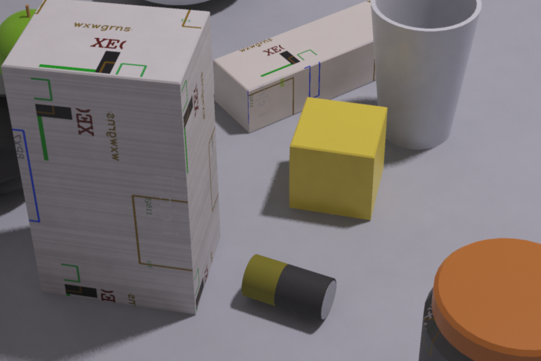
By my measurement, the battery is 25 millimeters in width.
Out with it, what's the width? 25 millimeters
